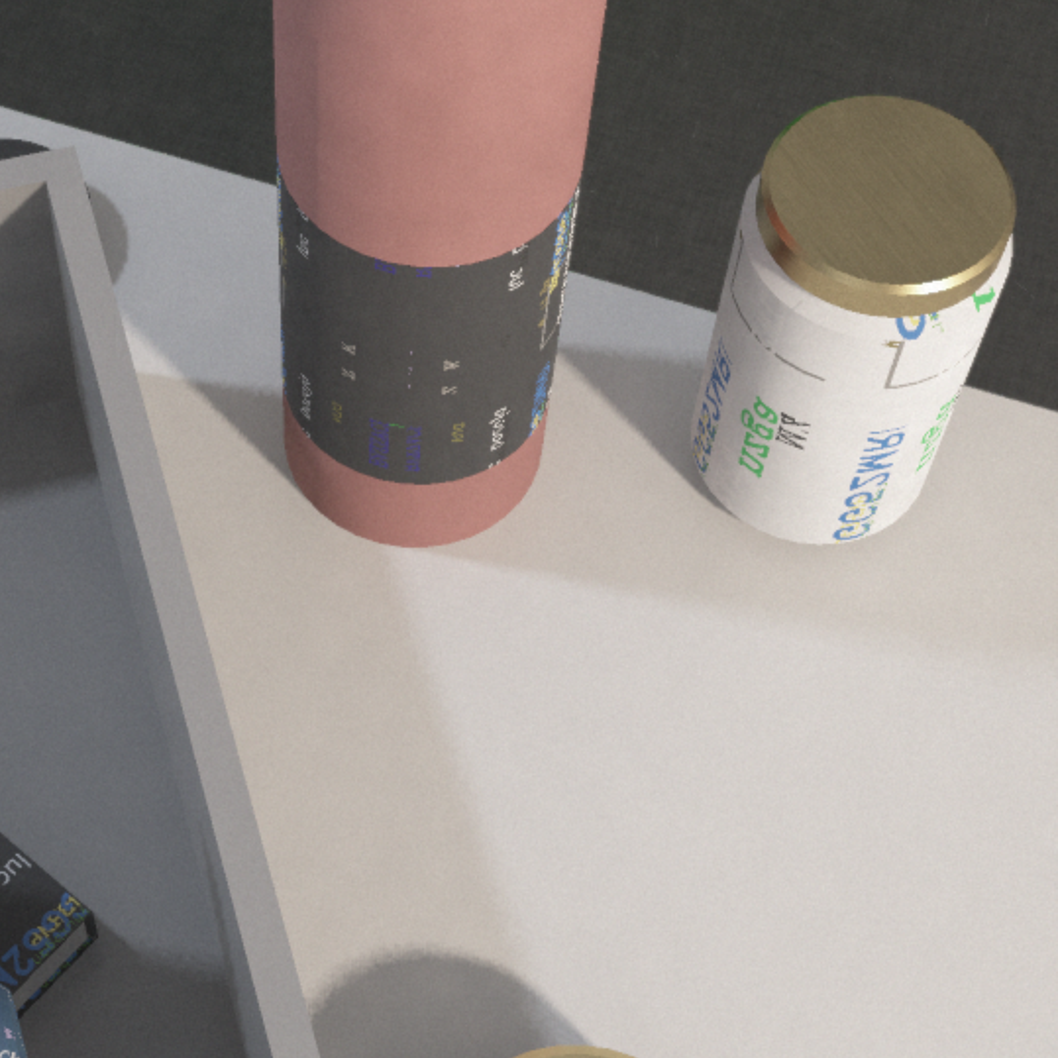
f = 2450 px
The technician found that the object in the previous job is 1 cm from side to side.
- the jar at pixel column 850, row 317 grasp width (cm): 8
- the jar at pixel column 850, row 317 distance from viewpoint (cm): 70
